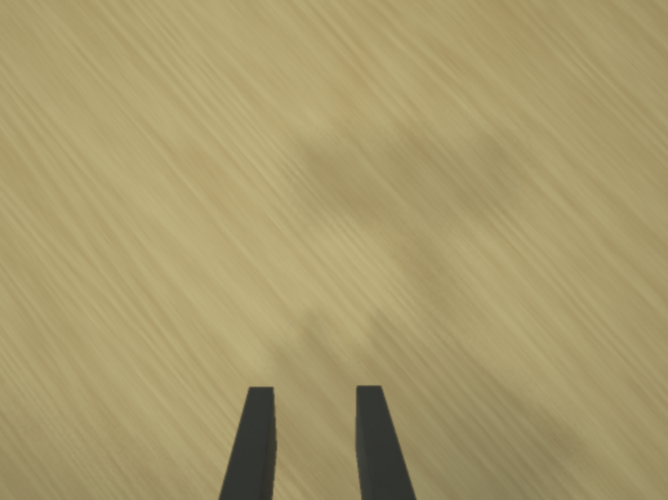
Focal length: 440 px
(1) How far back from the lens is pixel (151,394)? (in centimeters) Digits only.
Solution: 18
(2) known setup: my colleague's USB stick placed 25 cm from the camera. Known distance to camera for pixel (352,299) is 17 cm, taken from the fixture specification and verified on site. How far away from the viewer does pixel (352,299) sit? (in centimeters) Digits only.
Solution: 17
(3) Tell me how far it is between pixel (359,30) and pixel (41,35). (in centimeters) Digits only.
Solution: 13
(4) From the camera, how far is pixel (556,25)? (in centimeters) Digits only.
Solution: 16
